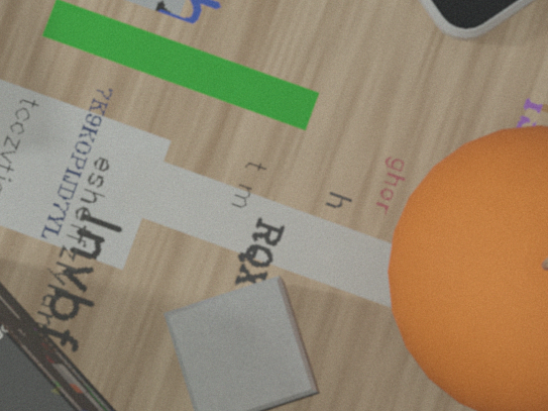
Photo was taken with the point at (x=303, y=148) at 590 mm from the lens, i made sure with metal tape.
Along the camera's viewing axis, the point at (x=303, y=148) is 590 mm out.
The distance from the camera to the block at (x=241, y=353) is 554 mm.
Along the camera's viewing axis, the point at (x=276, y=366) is 553 mm out.
